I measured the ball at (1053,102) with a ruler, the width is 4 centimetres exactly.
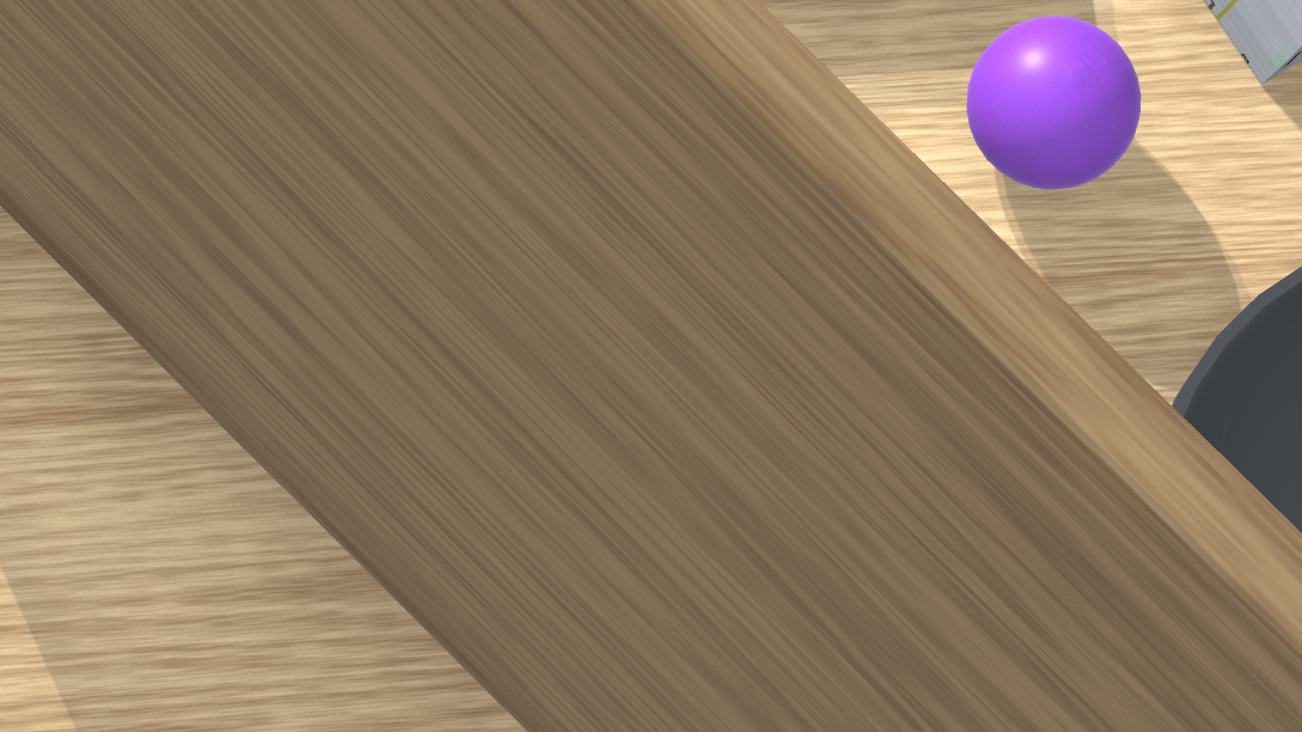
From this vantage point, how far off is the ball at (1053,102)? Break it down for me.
True size = 4.0 cm (from the question)
Endpoints: (967, 102), (1139, 102)
Size in pixels = 1139 − 967 = 172 px
Focal length ≈ 4570 px
Distance from the camera = focal length × true size / size in pixels = 4570 × 4.0 / 172 = 106.3 cm
